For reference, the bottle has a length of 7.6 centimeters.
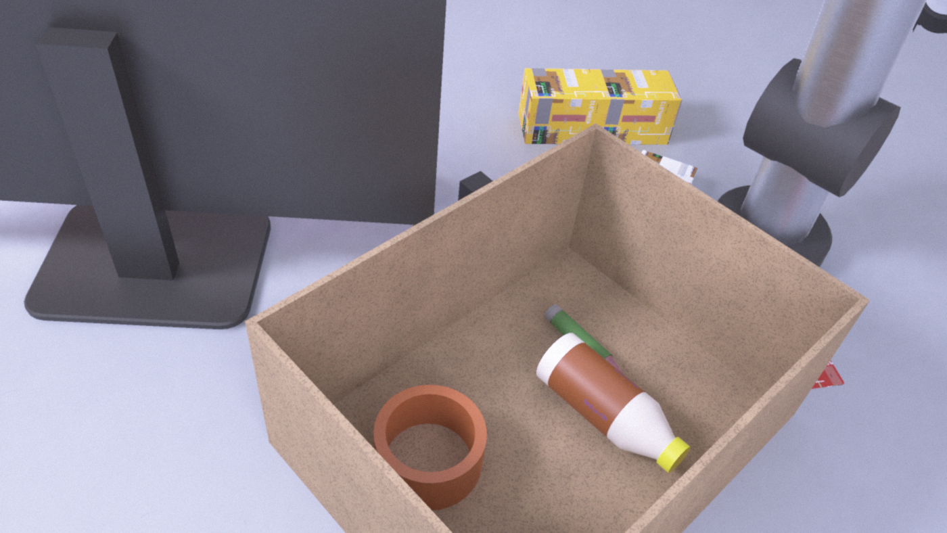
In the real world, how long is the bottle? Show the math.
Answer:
True span = 7.6 cm (as stated)
There's nothing to calculate: the length is 7.6 cm.
